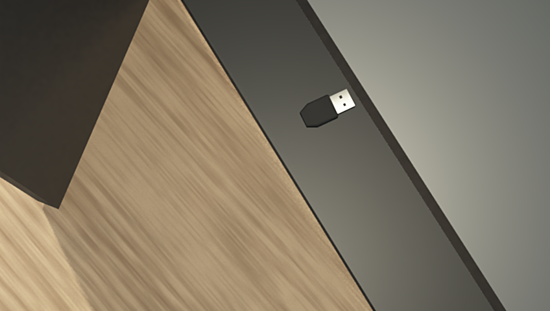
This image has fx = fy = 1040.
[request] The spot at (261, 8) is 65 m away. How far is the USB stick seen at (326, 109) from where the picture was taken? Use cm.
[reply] 63 cm
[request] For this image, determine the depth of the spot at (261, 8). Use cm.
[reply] About 64.9 cm, going by the photo. Is 65 m a typo?
